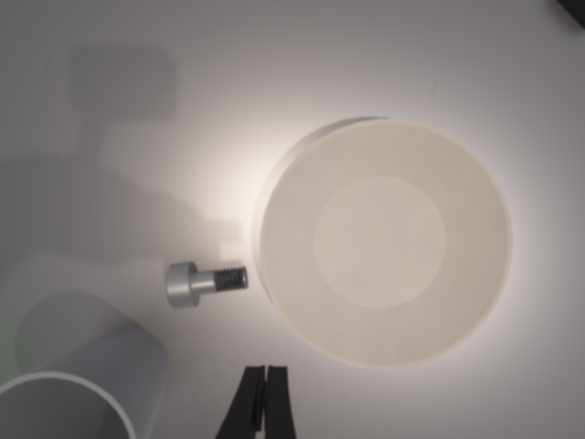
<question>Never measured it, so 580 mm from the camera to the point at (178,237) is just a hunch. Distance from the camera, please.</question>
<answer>About 289 mm</answer>
